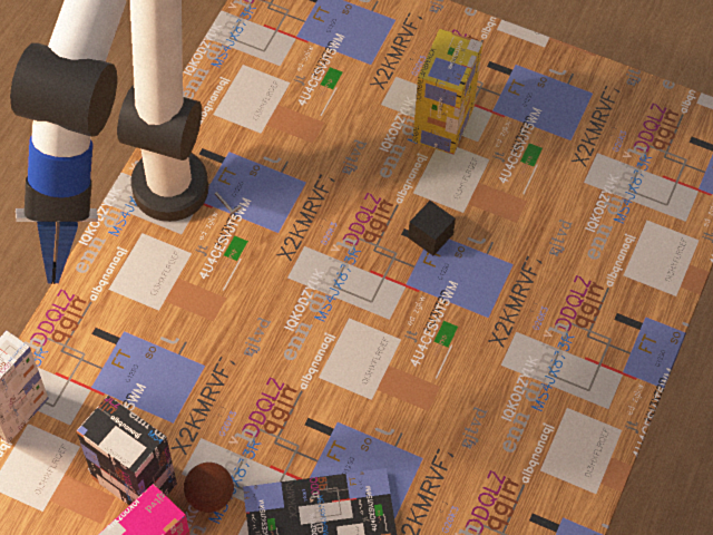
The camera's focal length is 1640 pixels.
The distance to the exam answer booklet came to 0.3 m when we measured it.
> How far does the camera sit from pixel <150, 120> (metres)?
Close to 2.24 m.
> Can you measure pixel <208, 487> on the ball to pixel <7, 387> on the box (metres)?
Roughly 0.29 m.
